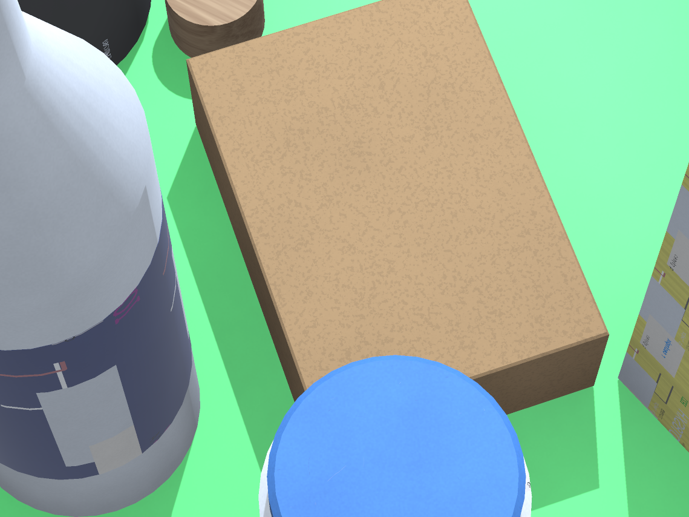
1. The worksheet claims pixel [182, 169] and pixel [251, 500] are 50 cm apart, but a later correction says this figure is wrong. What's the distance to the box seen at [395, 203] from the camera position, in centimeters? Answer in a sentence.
Relative to the camera, the box seen at [395, 203] sits at a depth of 67 cm.
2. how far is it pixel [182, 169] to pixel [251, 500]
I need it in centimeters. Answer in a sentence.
A string stretched from pixel [182, 169] to pixel [251, 500] would measure 12 cm.
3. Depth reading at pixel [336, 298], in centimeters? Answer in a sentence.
Measured from the camera, pixel [336, 298] is 66 cm away.
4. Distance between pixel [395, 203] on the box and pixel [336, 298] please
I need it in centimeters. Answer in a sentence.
A straight line from pixel [395, 203] on the box to pixel [336, 298] would be 4 cm long.
